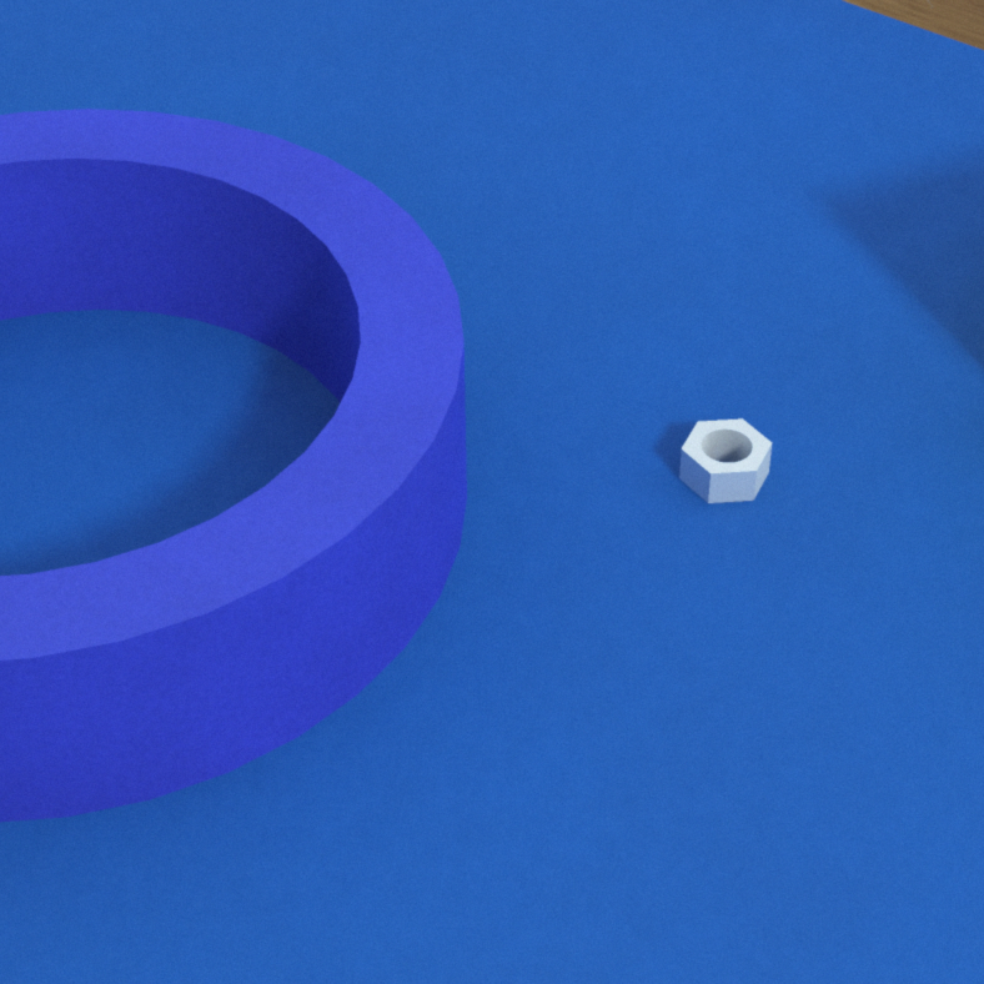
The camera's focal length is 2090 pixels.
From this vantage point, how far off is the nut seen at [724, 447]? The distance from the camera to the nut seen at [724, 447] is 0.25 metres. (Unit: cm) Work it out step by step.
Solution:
Distance from the camera = 25.0 cm, as given
So the depth is 25.0 cm.
